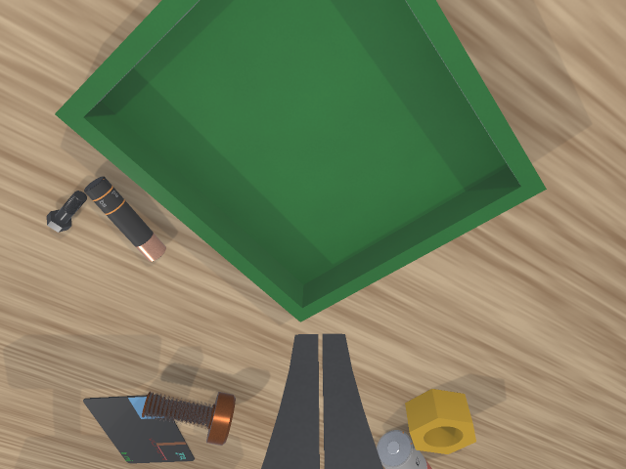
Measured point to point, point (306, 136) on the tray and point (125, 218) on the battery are 89mm apart.
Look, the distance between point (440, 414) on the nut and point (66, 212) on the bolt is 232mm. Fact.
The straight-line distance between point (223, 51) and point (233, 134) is 32mm.
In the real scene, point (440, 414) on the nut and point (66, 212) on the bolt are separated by 232mm, point to point.
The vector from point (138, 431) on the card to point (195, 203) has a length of 216mm.
